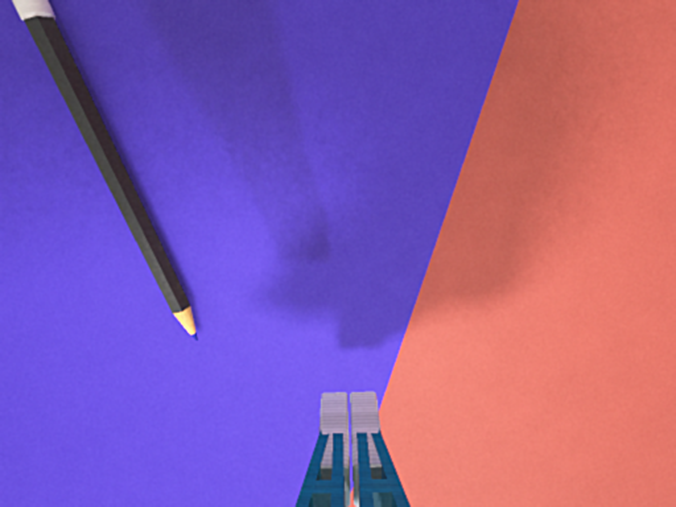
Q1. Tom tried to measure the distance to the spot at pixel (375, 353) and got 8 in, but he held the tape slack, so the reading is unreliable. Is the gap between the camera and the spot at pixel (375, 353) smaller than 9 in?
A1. Yep

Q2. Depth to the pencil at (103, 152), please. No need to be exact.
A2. Approx. 4 in

